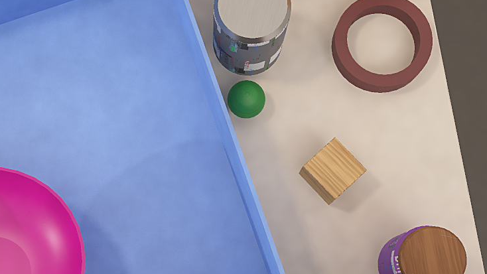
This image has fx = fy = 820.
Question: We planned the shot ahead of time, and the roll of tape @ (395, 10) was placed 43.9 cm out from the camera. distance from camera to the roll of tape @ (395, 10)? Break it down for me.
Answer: Distance ~ 43.9 cm (as stated)
Answer: 43.9 cm
